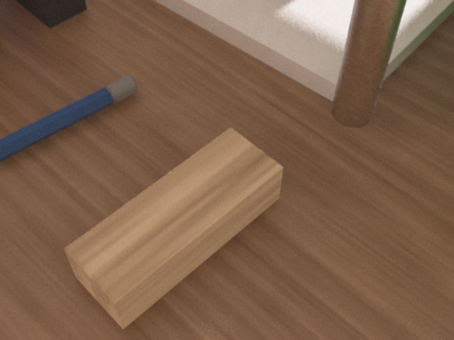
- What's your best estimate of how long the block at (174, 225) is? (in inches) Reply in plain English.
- Looks like 3.1 inches.
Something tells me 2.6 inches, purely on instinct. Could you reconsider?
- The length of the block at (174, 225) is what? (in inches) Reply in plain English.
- It comes to about 3.1 inches.
